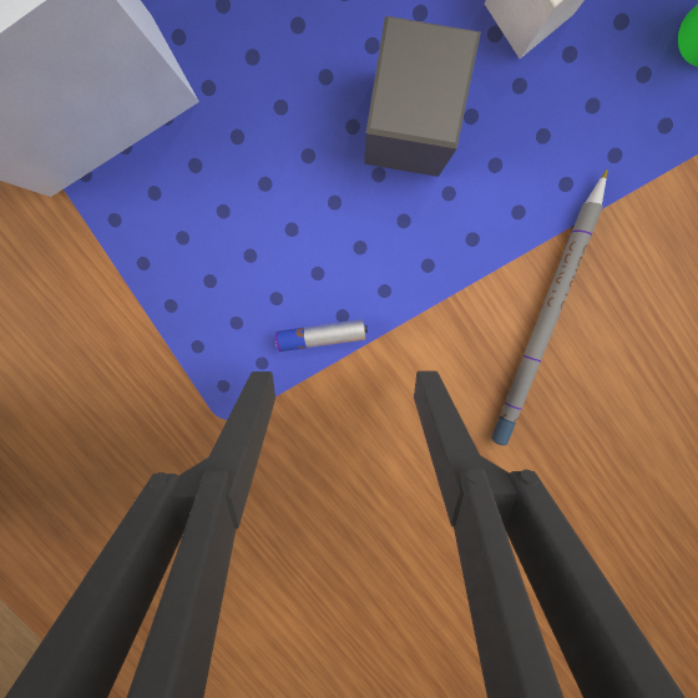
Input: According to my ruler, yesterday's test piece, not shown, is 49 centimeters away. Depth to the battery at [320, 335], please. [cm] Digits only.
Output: 16.2
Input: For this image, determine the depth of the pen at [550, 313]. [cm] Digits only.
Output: 16
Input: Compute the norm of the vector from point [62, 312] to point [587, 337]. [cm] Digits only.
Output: 27.2
